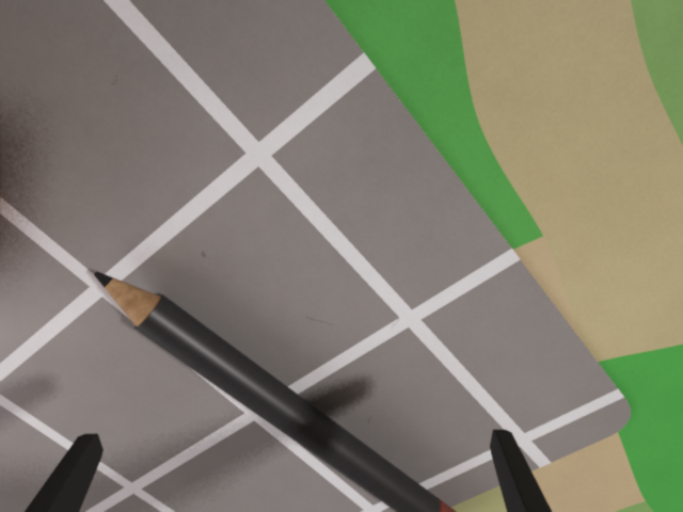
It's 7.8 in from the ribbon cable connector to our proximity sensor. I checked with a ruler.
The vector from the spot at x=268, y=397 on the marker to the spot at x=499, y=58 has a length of 4 in.
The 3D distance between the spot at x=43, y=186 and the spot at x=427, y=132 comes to 3.6 in.
